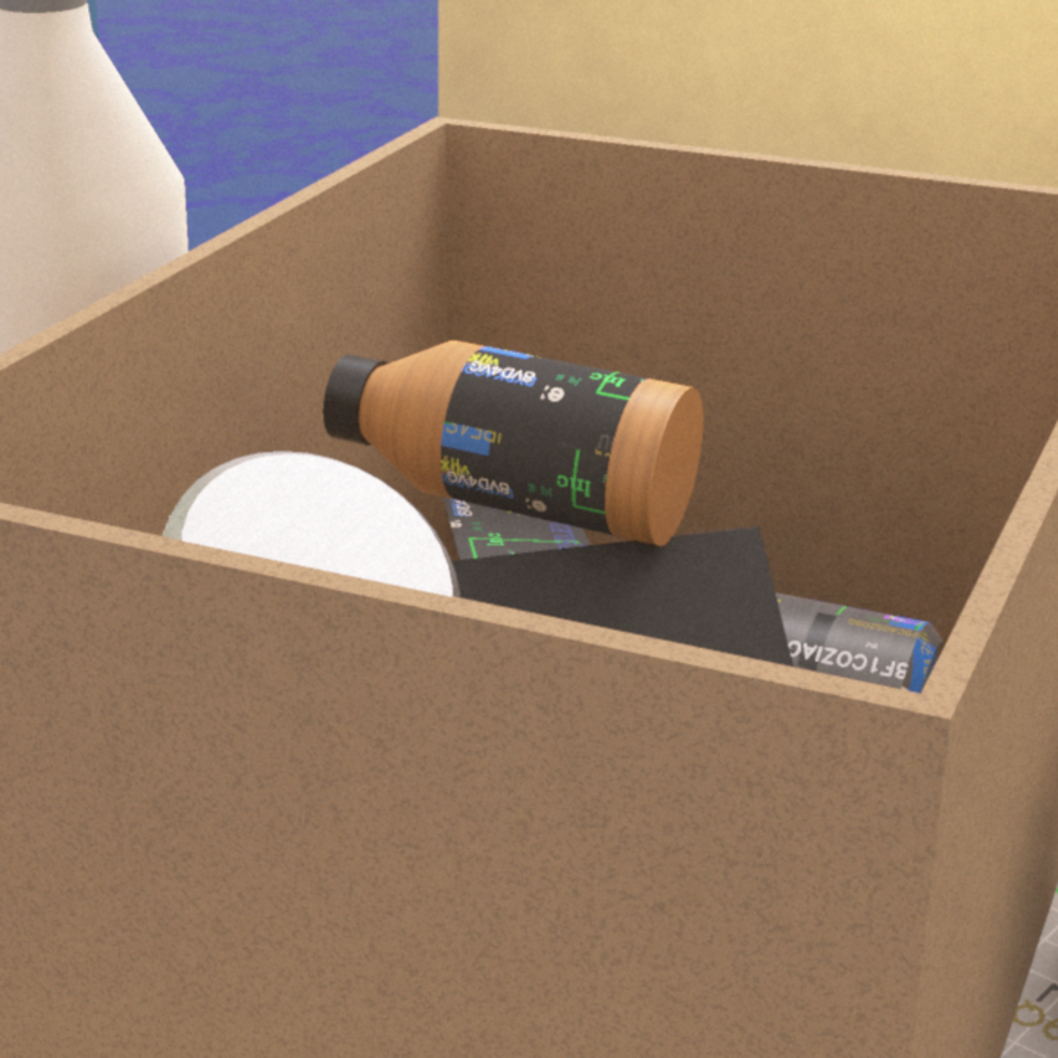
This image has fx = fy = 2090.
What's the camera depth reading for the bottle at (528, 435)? Somewhere near 67.9cm.
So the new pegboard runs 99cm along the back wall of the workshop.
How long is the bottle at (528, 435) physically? around 12.9cm
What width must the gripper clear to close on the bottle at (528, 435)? Looks like 5.1cm.
